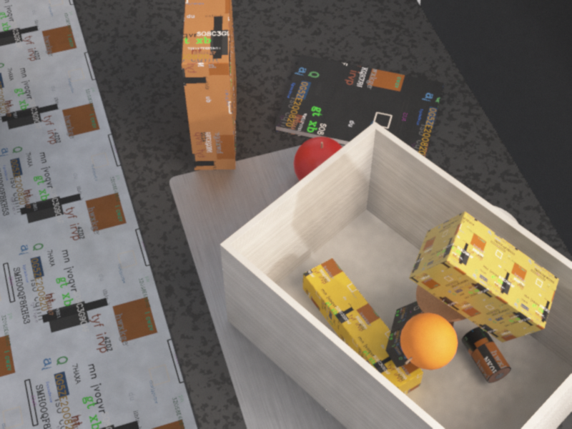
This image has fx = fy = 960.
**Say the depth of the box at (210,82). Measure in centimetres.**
121.4 cm.

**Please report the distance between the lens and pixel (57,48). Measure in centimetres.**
283.1 cm.

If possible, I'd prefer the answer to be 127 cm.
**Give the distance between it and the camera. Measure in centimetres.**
283.1 cm.

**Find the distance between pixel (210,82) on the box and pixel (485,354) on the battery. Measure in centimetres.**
47.9 cm.

